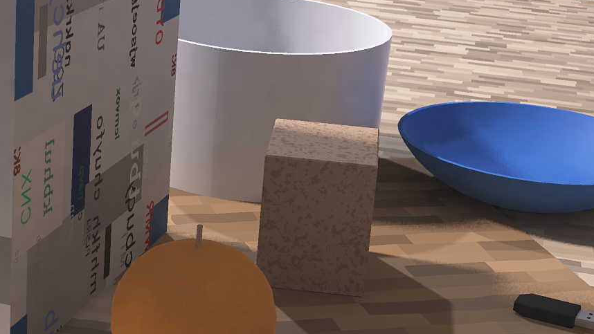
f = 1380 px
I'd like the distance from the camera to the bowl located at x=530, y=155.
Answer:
37.7in
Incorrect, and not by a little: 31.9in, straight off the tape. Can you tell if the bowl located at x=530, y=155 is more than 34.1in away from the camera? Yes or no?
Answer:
no
